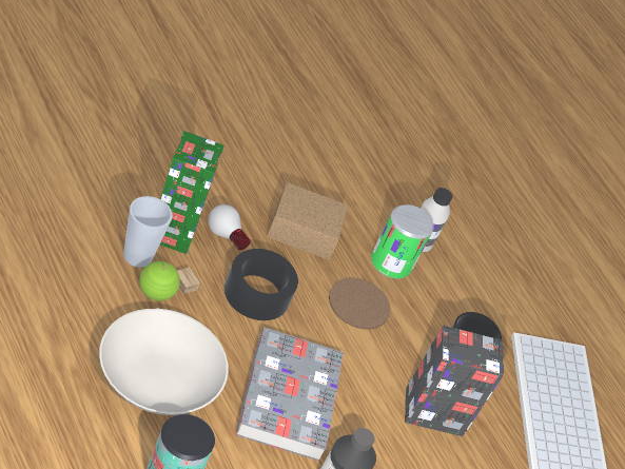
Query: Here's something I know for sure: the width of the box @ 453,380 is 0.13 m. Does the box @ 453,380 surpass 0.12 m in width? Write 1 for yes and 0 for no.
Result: 1
